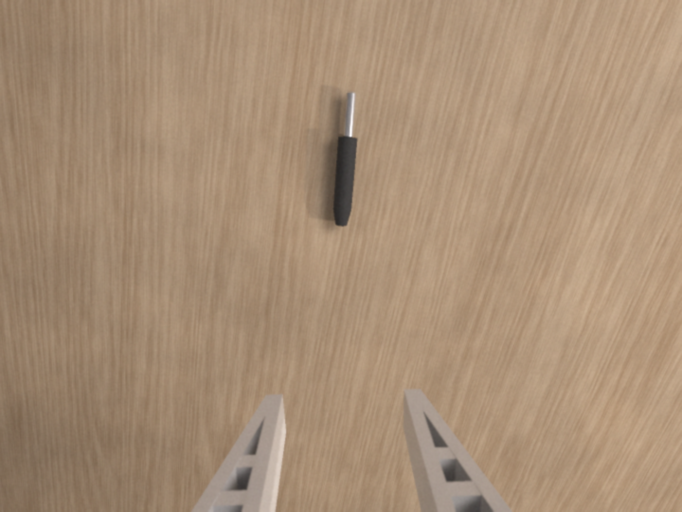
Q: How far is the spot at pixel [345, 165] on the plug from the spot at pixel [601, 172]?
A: About 11.5 centimeters, straight-line.
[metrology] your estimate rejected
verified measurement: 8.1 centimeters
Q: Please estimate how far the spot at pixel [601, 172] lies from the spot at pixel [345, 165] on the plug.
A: 8.1 centimeters, going by the figure you gave.
